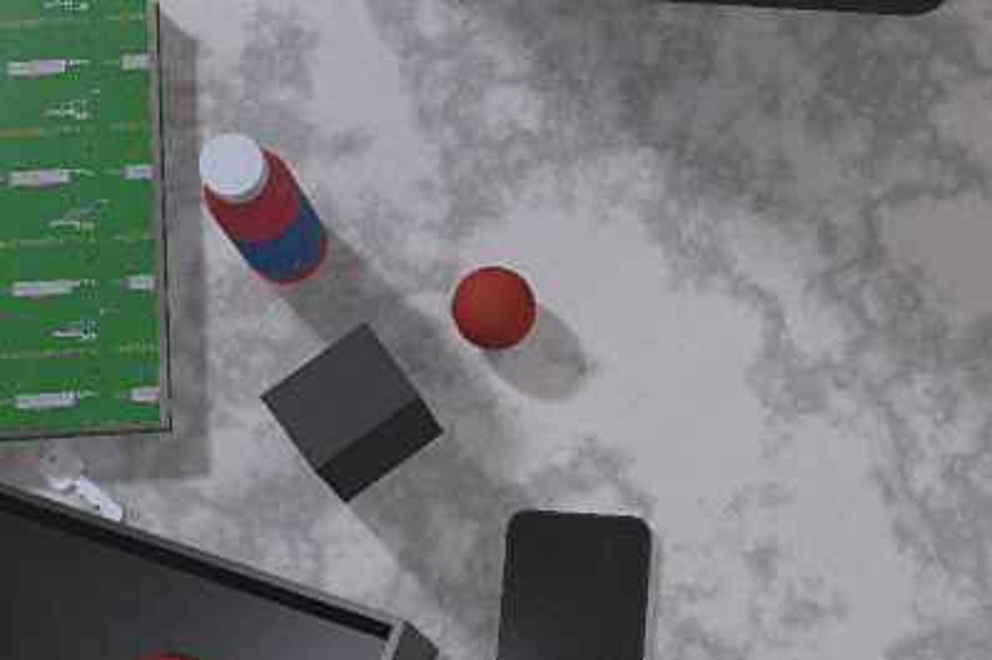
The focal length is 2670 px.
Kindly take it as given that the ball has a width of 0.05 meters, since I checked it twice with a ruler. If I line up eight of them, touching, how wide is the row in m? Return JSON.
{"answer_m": 0.4}
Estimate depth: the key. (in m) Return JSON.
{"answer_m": 1.66}
